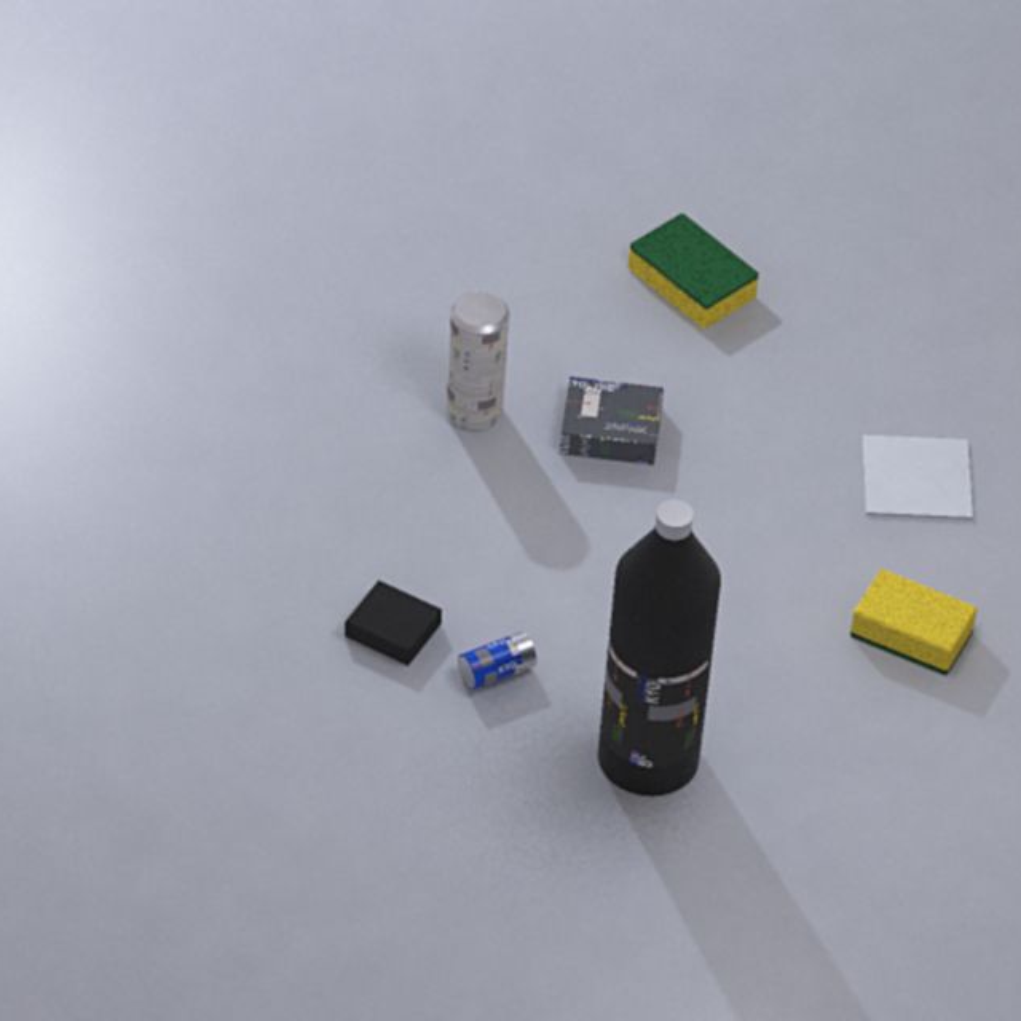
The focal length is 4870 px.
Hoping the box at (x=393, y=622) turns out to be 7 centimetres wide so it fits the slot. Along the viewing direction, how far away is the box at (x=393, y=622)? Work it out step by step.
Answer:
True span ≈ 7.0 cm
Edges: (357, 606), (428, 639)
Span in the image = √((428 - 357)² + (639 - 606)²) = 78 px
Depth = focal length · true span / span in the image = 4870 · 7.0 / 78 = 437.1 cm
